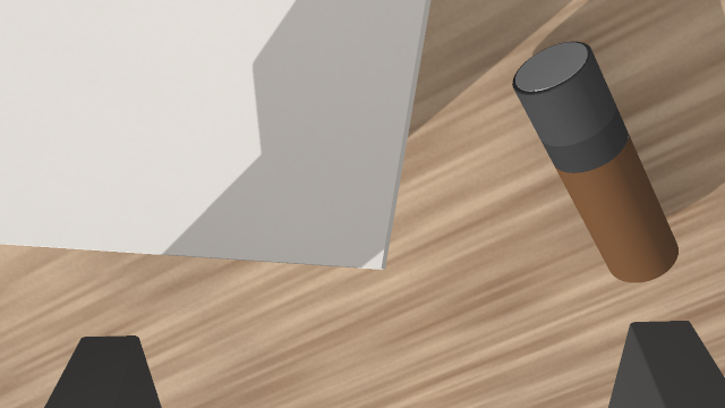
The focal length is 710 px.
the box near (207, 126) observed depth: 9.8 cm.
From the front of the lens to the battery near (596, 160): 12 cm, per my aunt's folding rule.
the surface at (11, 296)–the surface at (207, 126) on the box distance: 8.5 cm.
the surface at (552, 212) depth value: 14.3 cm.
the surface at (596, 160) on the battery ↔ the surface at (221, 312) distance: 8.5 cm.
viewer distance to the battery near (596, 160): 12 cm.
